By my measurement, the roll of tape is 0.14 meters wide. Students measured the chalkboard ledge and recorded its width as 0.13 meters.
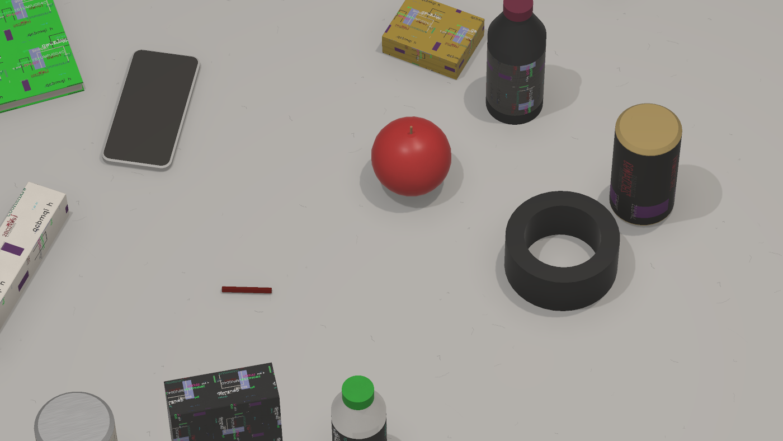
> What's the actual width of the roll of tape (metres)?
0.14 meters.
